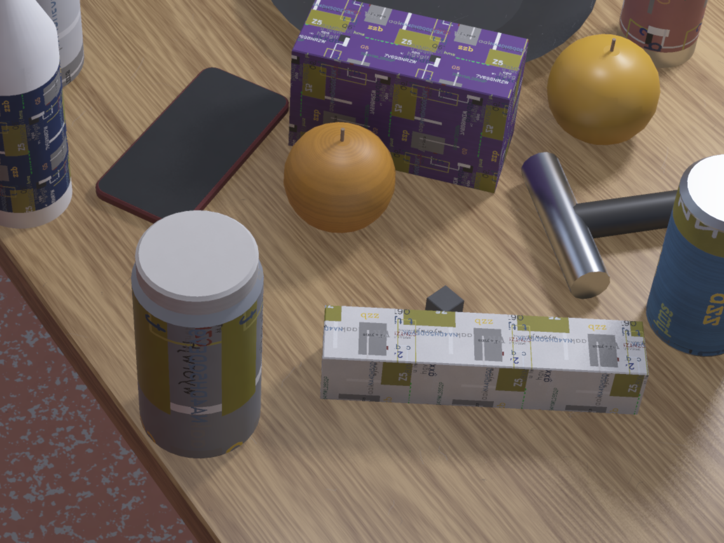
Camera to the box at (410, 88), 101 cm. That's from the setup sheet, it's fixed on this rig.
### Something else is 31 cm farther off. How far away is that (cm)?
132 cm.

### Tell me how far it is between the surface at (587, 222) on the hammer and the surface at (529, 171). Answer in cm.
5 cm.

